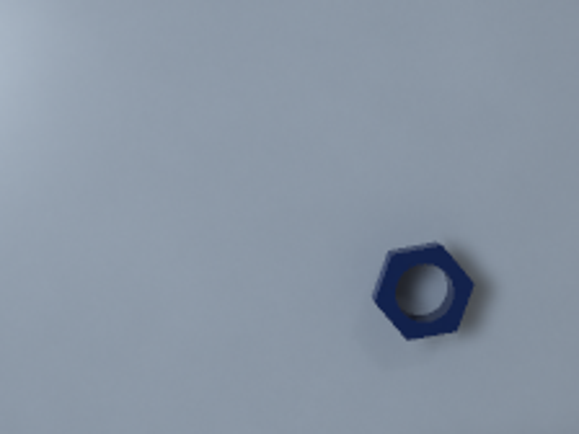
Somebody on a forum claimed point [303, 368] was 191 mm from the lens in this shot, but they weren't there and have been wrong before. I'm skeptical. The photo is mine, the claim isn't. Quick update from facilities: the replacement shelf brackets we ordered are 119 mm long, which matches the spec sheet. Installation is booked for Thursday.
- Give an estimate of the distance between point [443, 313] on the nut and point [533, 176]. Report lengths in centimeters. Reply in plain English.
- Just about 3.8 cm.
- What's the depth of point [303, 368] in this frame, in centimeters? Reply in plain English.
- It's about 22.5 cm away.
